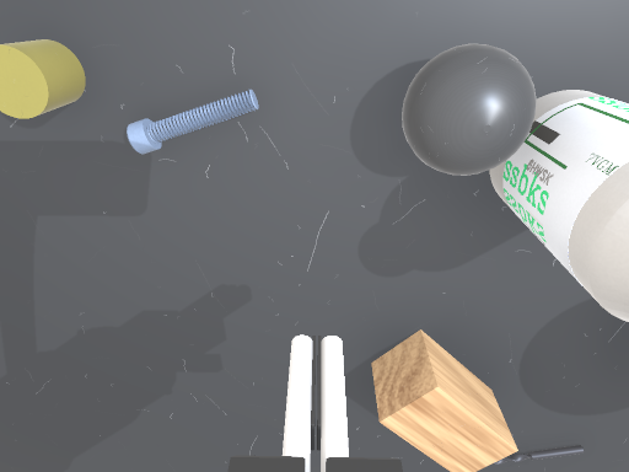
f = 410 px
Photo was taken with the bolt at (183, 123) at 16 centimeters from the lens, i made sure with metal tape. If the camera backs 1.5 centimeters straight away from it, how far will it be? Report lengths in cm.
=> 17.5
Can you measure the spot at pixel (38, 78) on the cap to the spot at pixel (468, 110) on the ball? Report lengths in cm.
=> 14
